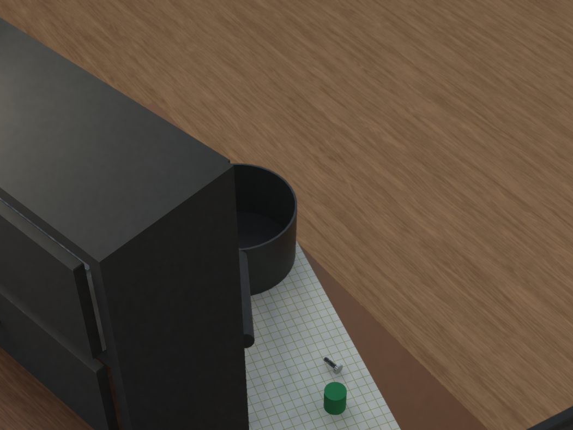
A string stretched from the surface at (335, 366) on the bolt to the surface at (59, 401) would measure 14 inches.
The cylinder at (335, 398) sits 50 inches from the camera.
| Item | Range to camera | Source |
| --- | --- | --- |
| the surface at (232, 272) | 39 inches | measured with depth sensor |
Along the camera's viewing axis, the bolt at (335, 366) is 50 inches out.
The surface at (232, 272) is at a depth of 39 inches.
